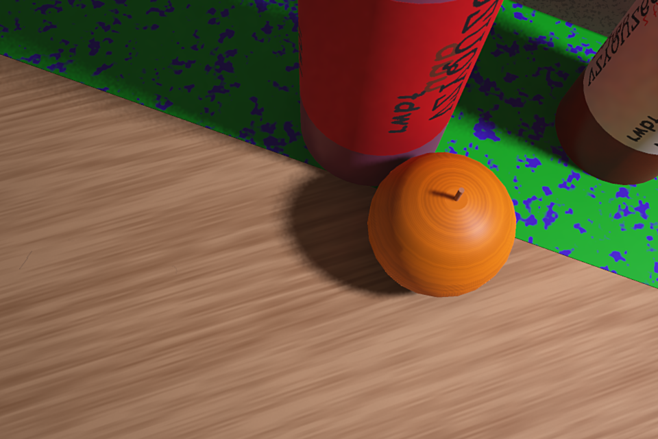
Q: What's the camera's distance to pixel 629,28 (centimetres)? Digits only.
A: 28
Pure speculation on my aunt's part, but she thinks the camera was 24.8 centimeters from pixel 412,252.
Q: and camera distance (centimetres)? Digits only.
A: 27
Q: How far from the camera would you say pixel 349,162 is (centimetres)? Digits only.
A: 32.1
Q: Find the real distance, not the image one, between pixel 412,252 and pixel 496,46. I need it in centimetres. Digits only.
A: 18.7
